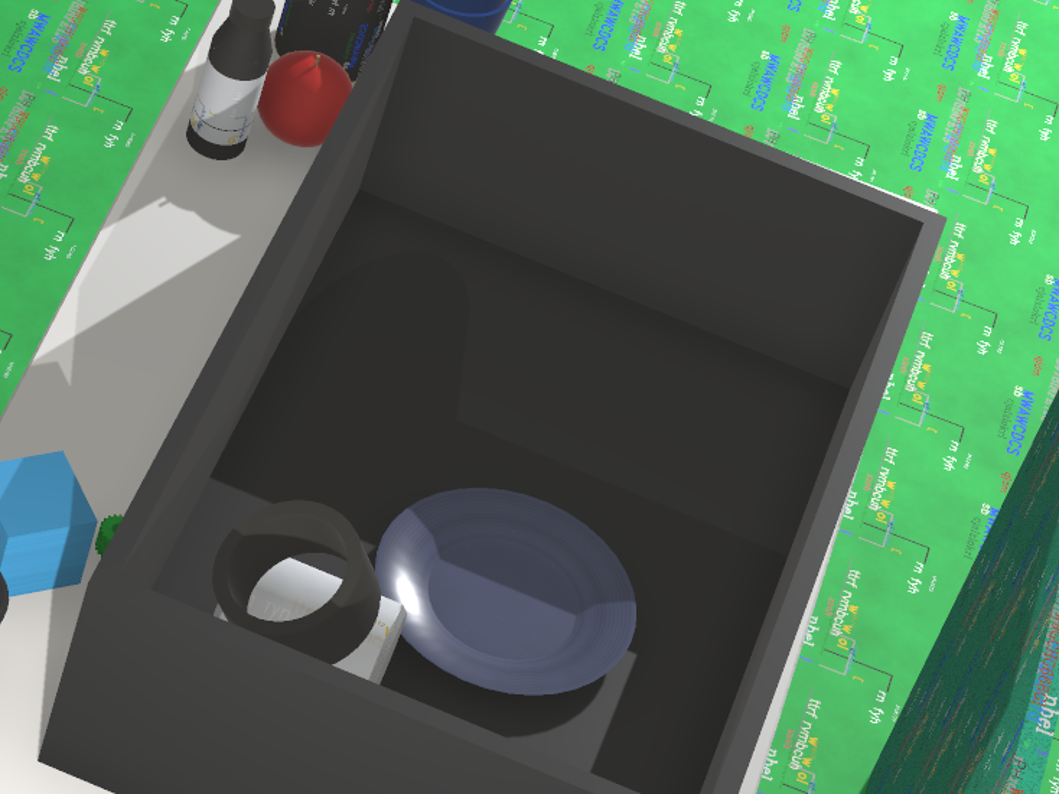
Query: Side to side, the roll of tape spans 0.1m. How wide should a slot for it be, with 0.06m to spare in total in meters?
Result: 0.16m
